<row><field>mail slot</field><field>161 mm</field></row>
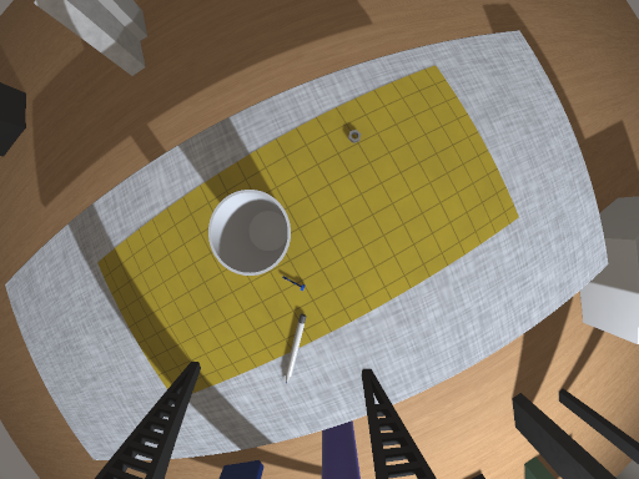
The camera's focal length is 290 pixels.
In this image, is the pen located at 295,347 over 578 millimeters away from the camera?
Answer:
No.
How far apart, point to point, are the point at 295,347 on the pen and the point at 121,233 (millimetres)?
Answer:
~338 millimeters.
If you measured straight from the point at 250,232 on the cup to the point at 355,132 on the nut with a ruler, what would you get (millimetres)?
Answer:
~203 millimeters.
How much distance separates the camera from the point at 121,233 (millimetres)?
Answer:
~402 millimeters.
